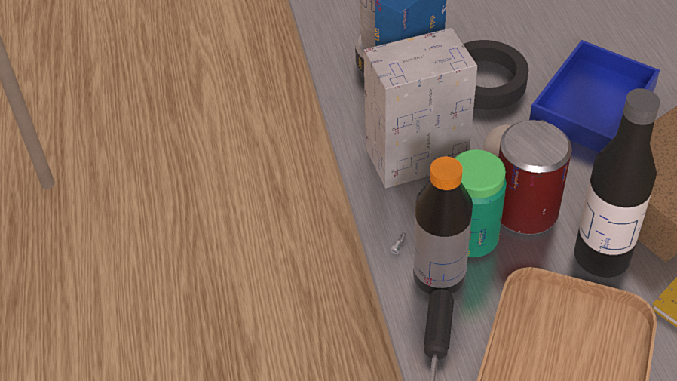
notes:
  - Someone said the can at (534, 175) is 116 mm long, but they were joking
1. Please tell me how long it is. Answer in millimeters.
124
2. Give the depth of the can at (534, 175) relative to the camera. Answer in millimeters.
949
